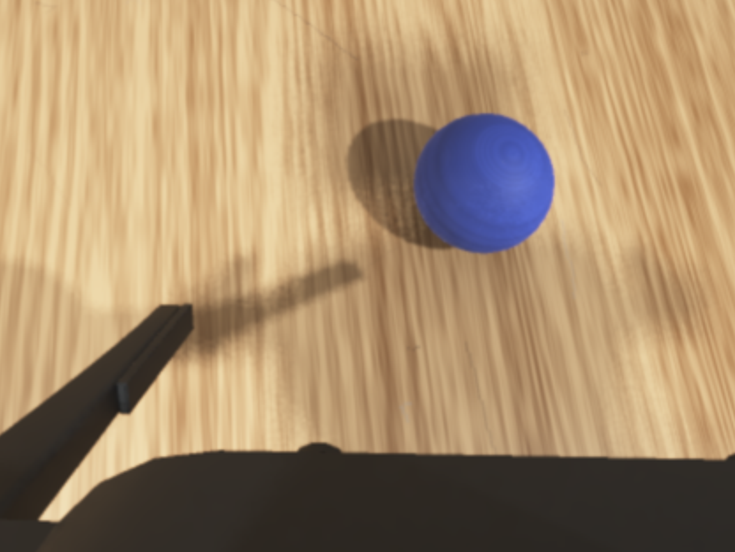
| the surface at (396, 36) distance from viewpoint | 22 centimetres |
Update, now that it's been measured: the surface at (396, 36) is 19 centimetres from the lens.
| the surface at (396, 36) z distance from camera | 19 centimetres |
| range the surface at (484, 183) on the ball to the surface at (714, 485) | 11 centimetres |
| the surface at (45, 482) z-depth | 7 centimetres |
